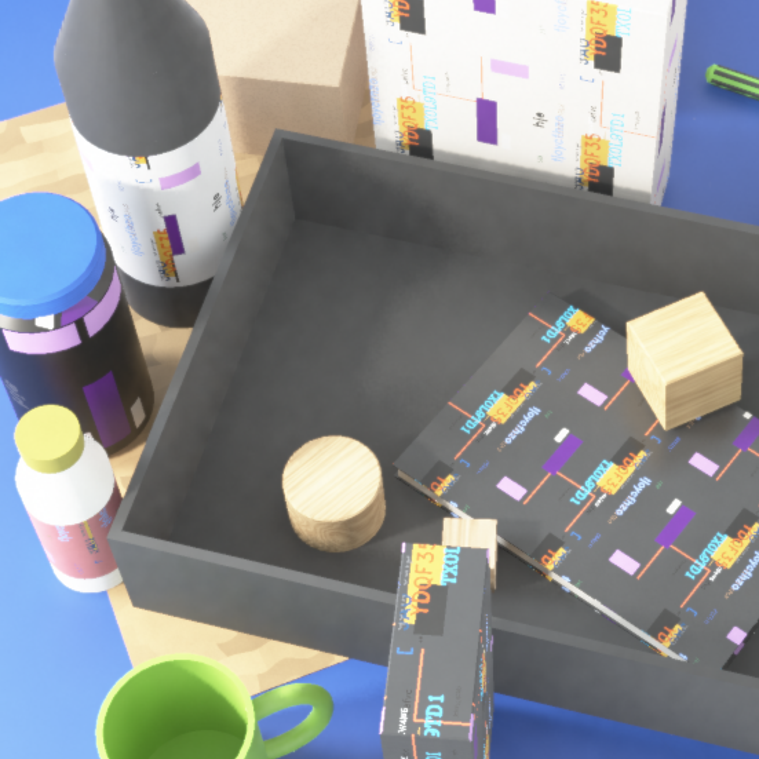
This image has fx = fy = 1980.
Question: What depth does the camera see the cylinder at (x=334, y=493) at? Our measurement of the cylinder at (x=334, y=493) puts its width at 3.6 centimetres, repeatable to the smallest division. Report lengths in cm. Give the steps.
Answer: True size = 3.6 cm (from the question)
Edges: (287, 502), (382, 486)
Apparent size = sqrt((382 - 287)**2 + (502 - 486)**2) = 96 px
Depth = focal length * true size / apparent size = 1980 * 3.6 / 96 = 74.2 cm
